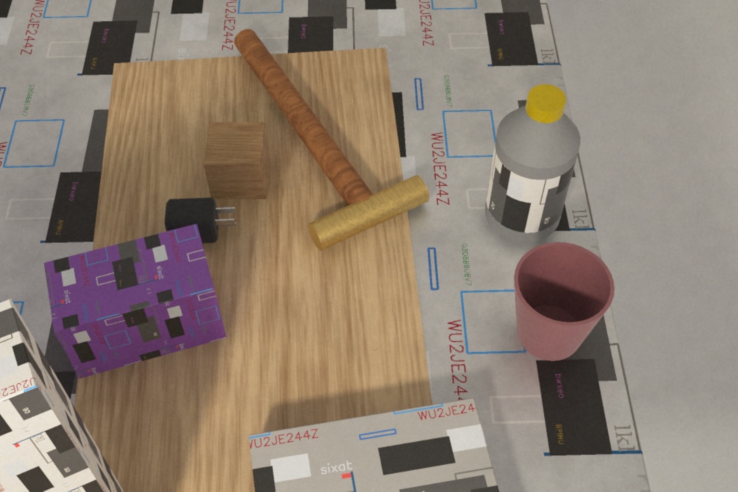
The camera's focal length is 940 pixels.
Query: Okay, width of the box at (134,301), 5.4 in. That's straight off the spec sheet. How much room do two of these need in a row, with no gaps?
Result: That comes to 10.8 in.
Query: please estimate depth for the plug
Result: 35.9 in from the camera.
